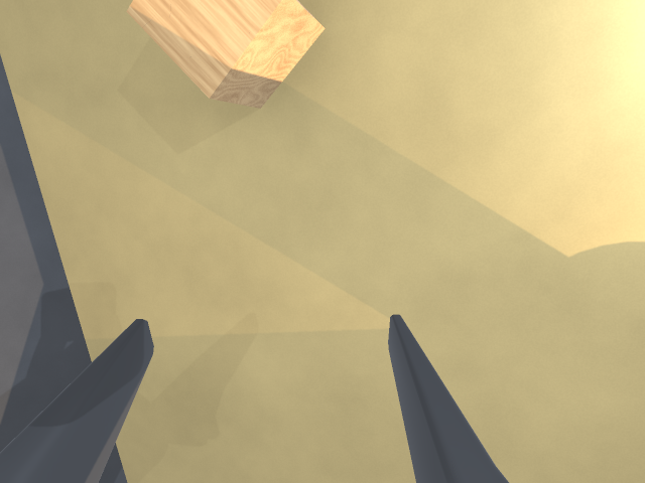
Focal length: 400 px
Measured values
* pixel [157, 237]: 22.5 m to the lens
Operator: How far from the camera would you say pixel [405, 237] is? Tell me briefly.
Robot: Approximately 18.6 centimetres.
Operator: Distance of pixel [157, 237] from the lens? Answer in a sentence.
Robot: About 22.5 centimetres, going by the photo. Is 22.5 m a typo?
